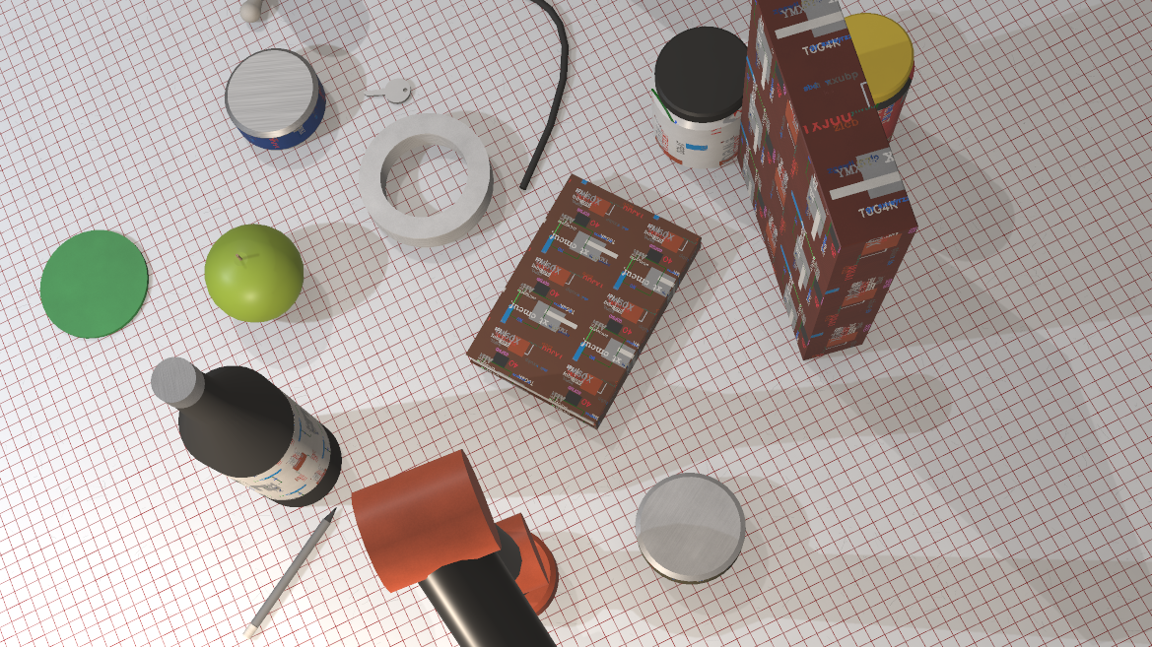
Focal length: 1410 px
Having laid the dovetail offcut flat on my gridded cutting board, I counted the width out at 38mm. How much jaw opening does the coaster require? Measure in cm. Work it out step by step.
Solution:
Distance ~ 125.0 cm
Edge pixels: (54, 324), (133, 244)
Size in pixels = sqrt((133 - 54)**2 + (324 - 244)**2) = 112 px
True size = distance * size in pixels / focal length = 125.0 * 112 / 1410 = 9.9 cm
